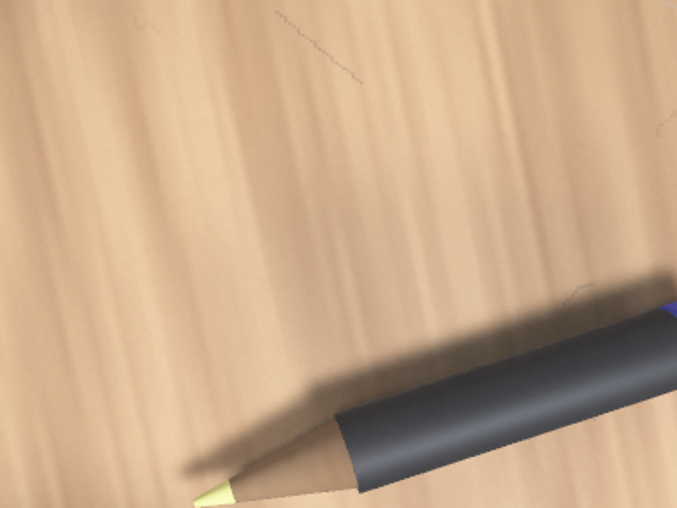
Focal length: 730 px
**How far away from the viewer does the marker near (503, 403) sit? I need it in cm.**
~12.3 centimetres

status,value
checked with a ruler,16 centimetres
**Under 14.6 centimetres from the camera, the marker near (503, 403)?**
No

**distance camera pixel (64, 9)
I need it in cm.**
~16.5 centimetres

